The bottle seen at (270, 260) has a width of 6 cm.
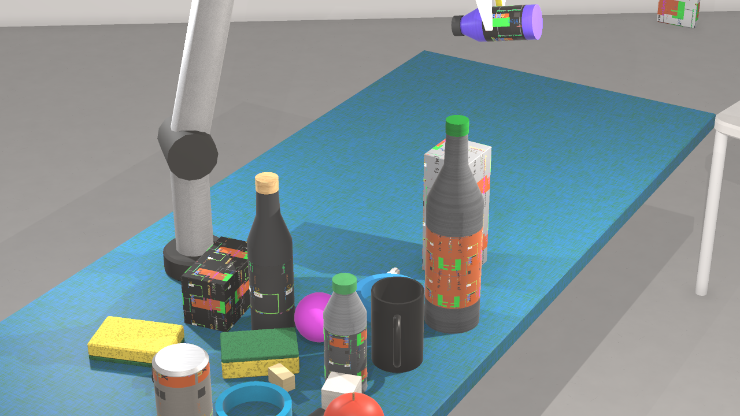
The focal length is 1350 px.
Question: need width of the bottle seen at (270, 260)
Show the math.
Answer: Physical span = 6.0 cm (your figure)
So the width is 6.0 cm.
